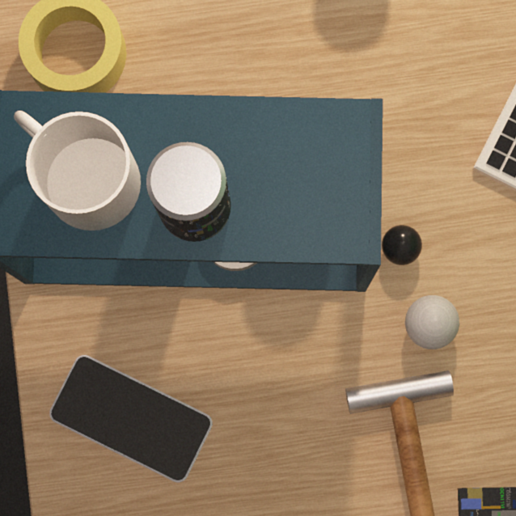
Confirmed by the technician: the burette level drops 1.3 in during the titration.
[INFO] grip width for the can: 2.5 in.
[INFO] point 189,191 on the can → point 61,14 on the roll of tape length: 16.9 in.
